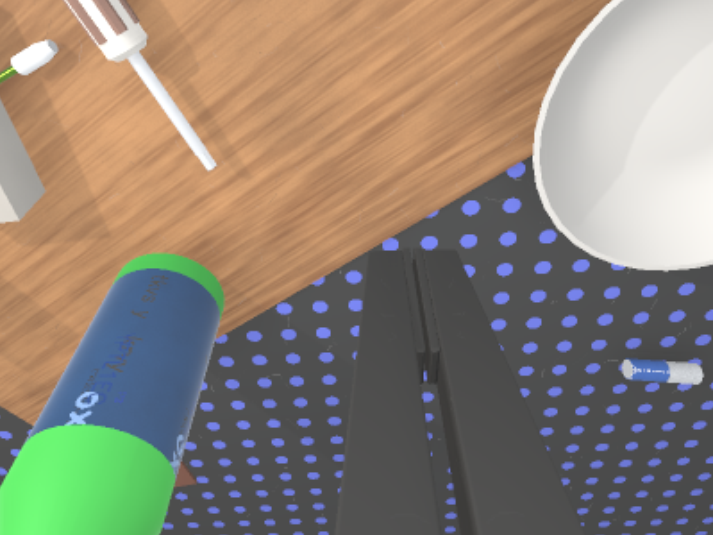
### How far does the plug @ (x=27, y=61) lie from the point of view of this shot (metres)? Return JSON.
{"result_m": 0.252}

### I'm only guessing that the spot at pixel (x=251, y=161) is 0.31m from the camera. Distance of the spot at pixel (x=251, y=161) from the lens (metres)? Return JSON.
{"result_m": 0.297}

